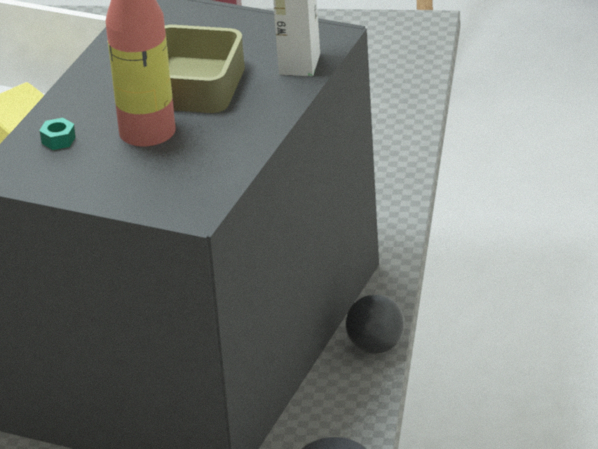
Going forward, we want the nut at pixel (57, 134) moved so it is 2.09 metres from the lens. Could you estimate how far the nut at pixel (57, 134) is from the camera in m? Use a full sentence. The nut at pixel (57, 134) has a depth from the camera of 2.68 m.
